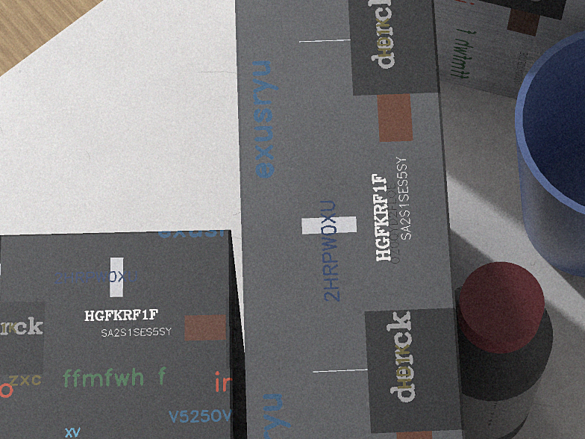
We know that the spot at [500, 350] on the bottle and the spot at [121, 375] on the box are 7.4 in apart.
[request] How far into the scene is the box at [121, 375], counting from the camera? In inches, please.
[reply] 27.7 in
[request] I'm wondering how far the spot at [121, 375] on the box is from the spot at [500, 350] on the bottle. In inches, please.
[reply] 7.4 in
